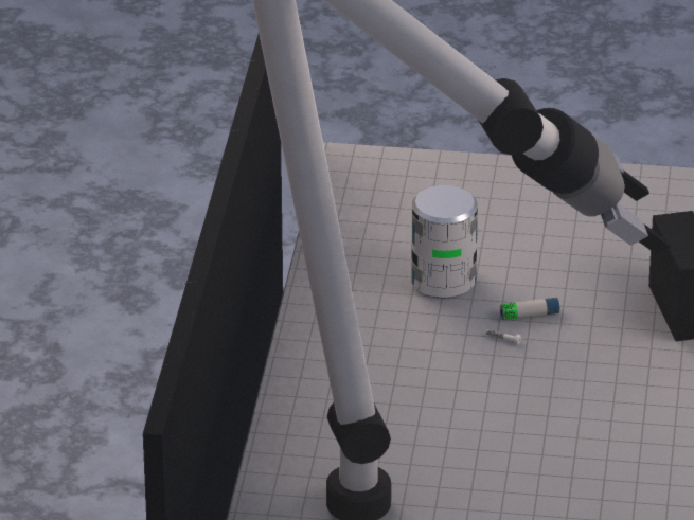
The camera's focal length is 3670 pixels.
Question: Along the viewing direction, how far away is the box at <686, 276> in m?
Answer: 4.03 m

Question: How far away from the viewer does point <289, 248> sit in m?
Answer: 5.82 m

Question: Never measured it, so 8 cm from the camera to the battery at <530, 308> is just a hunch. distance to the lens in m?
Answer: 4.11 m

